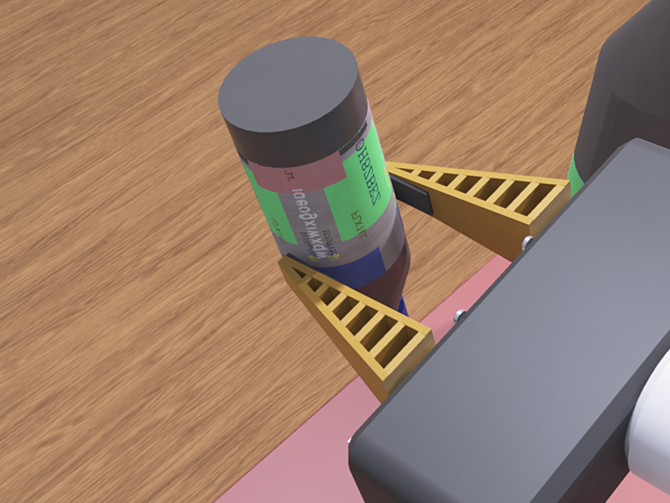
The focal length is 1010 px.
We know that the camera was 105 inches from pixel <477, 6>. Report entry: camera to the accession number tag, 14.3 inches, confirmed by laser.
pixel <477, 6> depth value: 105 inches
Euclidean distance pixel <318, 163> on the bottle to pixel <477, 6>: 94.4 inches
